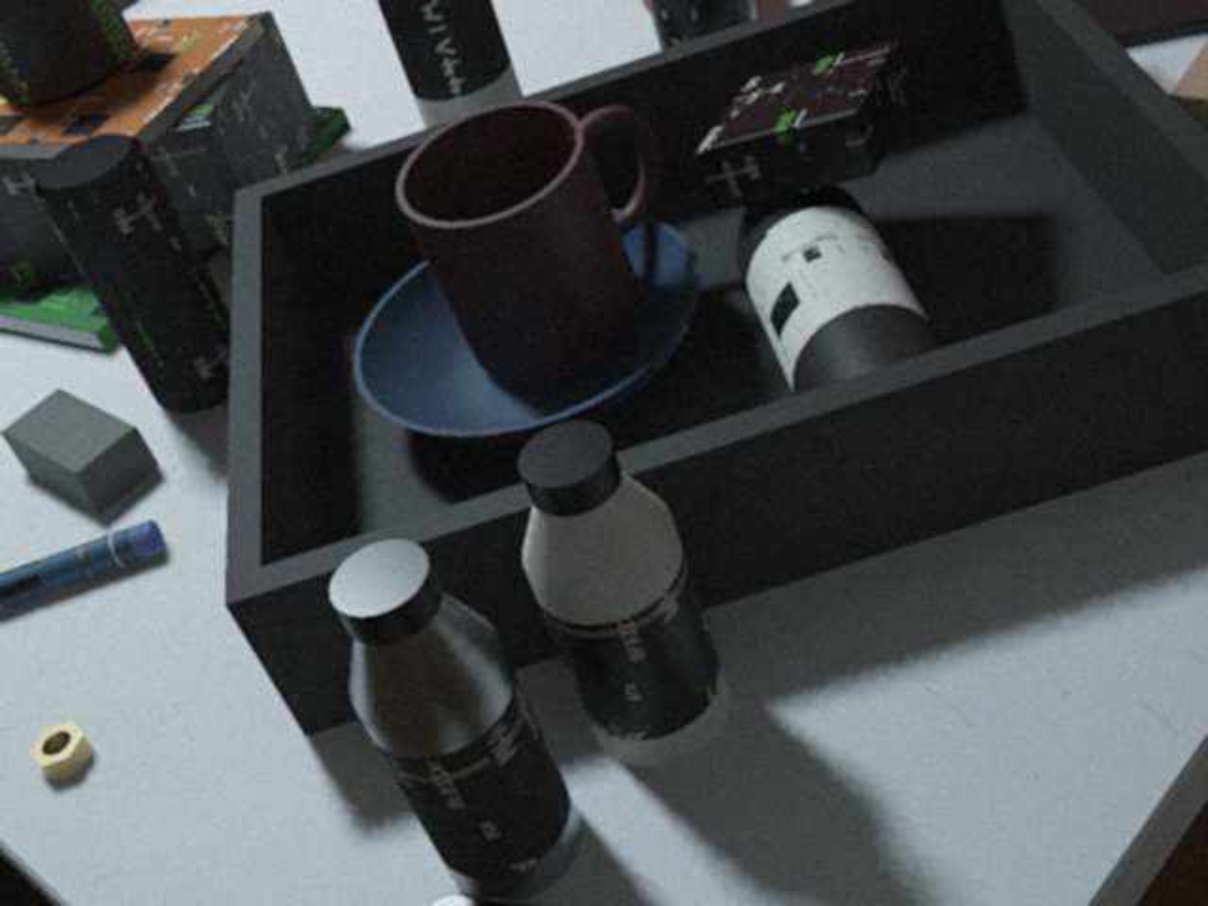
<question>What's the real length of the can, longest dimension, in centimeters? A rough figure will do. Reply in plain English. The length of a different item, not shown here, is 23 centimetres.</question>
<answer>The true length of the can, not its pixel size, is 14 centimetres.</answer>
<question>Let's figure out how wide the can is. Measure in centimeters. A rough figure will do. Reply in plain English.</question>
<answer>For the can, the width is 5 centimetres.</answer>
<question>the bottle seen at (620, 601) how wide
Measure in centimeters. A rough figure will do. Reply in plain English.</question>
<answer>For the bottle seen at (620, 601), the width is 5 centimetres.</answer>
